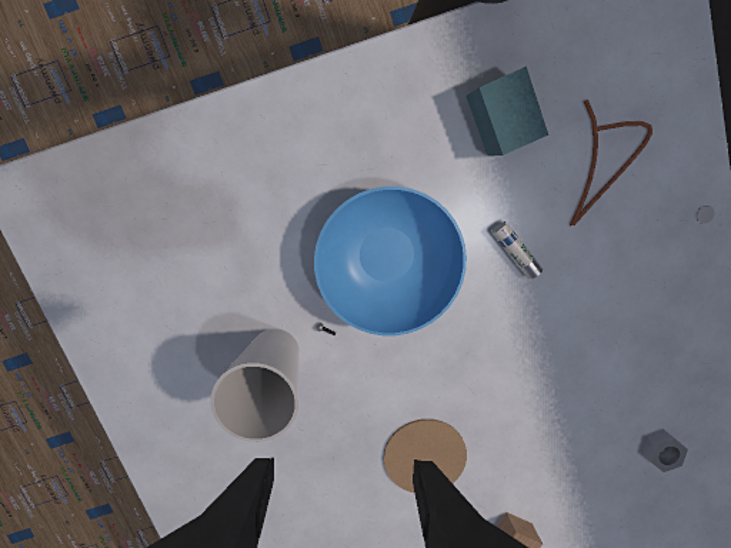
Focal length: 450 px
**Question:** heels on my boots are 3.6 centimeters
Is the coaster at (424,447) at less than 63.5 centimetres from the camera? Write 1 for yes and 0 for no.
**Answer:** 1

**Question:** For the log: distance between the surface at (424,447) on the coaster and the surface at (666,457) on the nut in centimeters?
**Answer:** 28.7 centimetres

